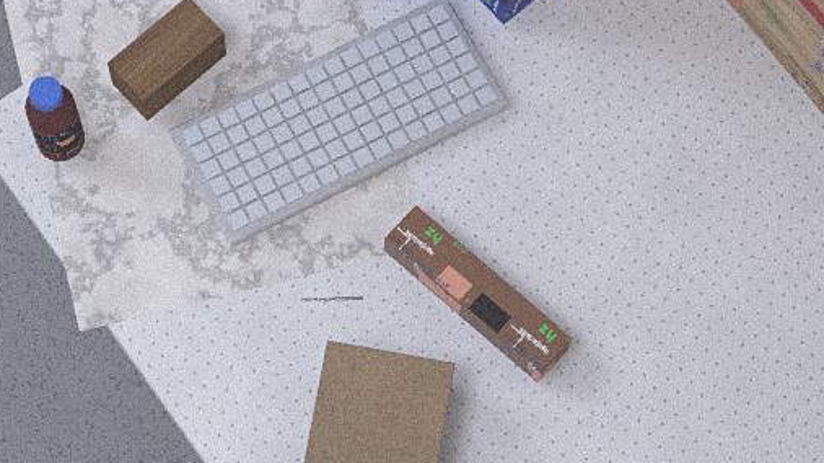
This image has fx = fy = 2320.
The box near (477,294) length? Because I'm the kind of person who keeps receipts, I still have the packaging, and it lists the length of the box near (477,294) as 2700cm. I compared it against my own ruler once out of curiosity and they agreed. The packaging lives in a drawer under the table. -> About 19cm, going by the photo. Is 2700cm a typo?
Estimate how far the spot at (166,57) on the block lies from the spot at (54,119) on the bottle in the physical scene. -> 13cm.
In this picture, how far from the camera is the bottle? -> 213cm.
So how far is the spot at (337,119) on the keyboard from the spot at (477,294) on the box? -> 22cm.
